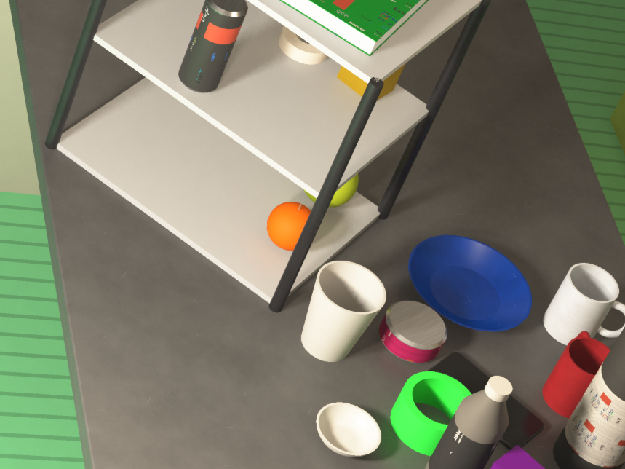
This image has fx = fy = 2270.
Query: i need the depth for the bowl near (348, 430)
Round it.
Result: 2.8 m
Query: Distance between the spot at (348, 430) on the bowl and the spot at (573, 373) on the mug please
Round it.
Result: 0.3 m
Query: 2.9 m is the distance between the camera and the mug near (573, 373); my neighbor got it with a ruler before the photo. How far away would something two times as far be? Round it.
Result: 5.8 m
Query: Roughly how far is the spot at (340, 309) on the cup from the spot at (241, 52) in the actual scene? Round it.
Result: 0.4 m
